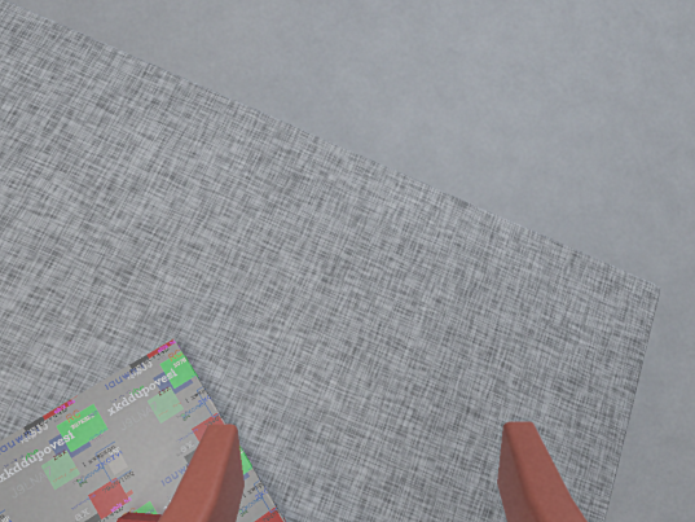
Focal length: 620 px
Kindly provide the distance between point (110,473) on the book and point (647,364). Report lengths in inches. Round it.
47 inches
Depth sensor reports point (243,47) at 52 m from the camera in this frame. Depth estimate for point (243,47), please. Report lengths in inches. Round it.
Roughly 52 inches. The 52 m figure must have the wrong number or unit.
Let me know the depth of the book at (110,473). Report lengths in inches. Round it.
13 inches
